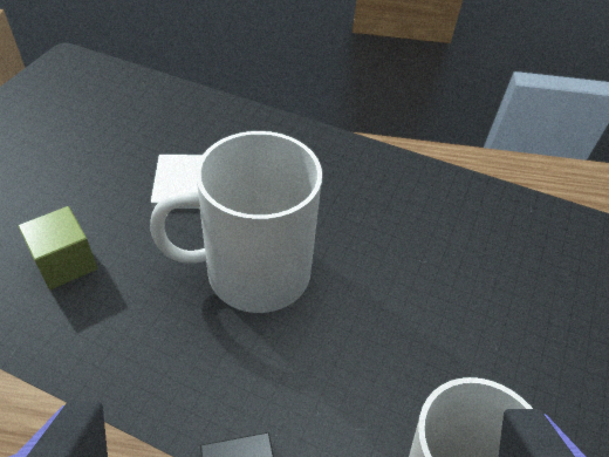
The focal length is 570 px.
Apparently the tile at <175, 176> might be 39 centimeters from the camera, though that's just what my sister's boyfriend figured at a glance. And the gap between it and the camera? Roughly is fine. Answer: approximately 51 centimeters
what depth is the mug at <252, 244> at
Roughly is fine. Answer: approximately 37 centimeters
